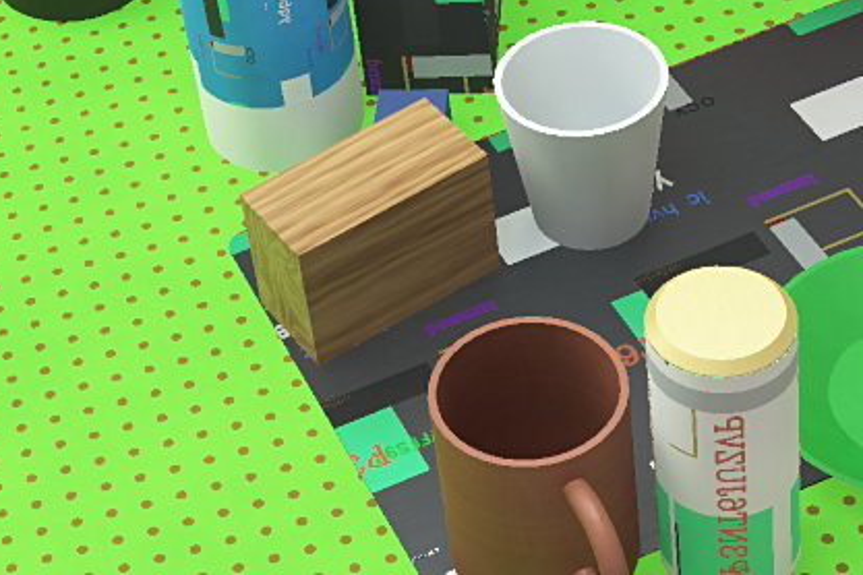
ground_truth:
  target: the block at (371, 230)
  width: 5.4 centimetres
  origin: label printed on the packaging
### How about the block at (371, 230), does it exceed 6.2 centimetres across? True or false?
False.

